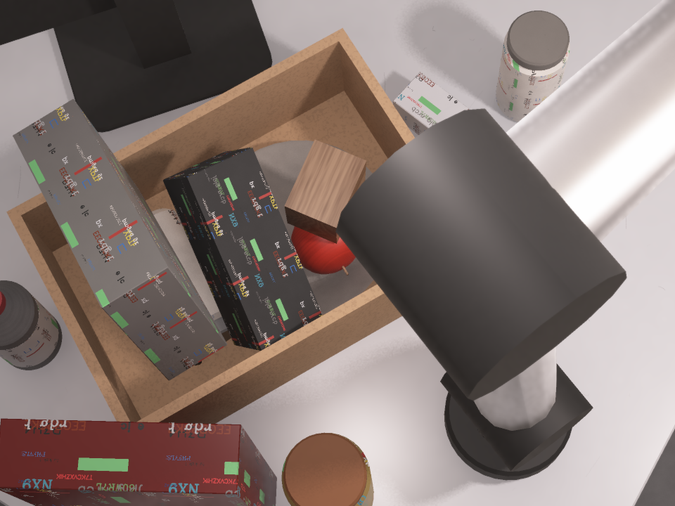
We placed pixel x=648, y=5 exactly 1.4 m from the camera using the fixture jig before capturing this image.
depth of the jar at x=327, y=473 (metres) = 1.122
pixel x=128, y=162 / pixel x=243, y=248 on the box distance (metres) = 0.168
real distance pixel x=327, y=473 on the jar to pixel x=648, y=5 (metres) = 0.639
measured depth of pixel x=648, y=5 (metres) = 1.4
